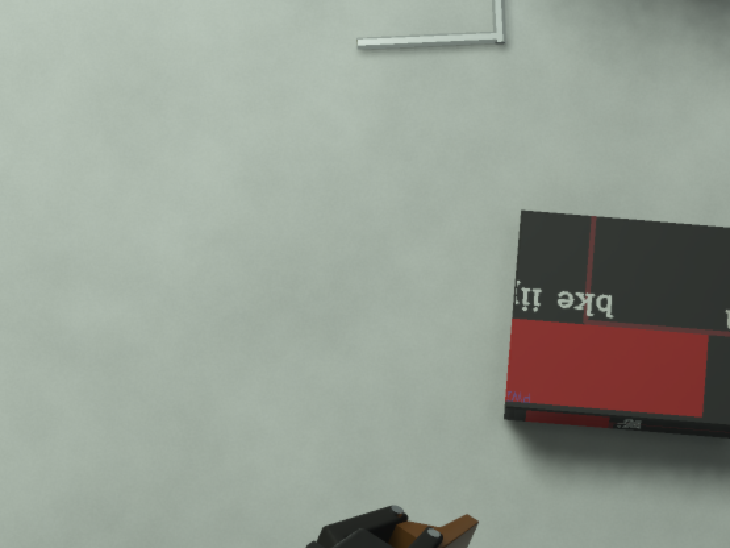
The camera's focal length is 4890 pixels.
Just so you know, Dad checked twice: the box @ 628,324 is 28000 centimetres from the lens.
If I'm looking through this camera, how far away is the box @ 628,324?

28000 centimetres can't be right. It looks like about 179 centimetres.

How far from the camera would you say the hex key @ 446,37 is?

Around 184 centimetres

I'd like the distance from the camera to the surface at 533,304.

Around 180 centimetres

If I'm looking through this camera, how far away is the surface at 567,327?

Around 179 centimetres

